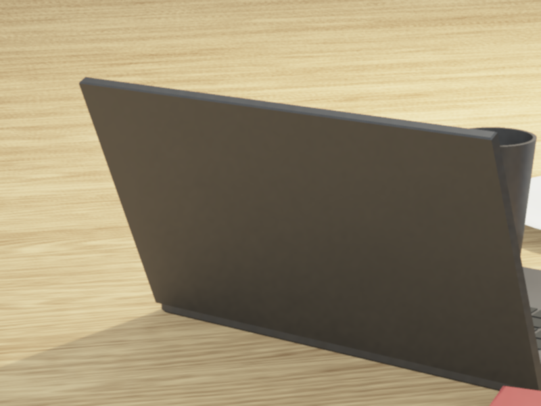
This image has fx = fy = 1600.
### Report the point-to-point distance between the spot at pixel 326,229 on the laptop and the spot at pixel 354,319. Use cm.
7.6

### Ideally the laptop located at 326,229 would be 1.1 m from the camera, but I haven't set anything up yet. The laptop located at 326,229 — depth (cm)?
104.8

